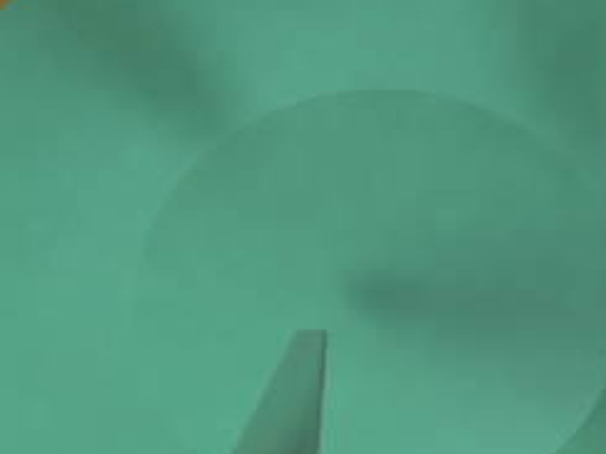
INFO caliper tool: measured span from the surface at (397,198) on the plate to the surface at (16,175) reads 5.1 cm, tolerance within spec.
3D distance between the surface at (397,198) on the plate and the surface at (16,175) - 5.1 cm.
